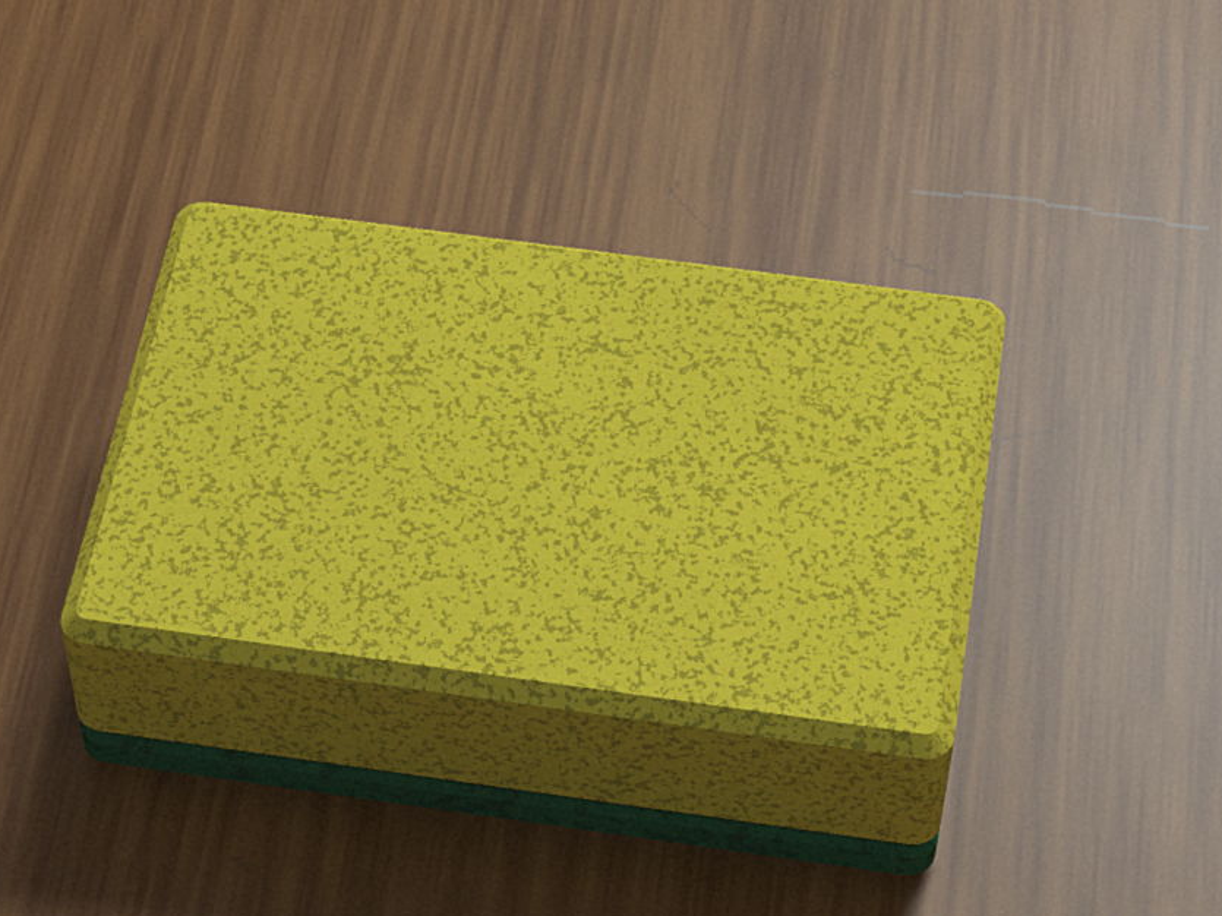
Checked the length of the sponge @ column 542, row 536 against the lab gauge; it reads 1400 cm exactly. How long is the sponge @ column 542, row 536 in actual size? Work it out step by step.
1400 cm can't be right, so I'll go by the picture.
Depth: about 43.8 cm
Edge pixels: (99, 480), (972, 591)
Apparent size = sqrt((972 - 99)^2 + (591 - 480)^2) = 880 px
Focal length: about 3810 px
Real size = depth * apparent size / focal length = 43.8 * 880 / 3810 = 10.1 cm
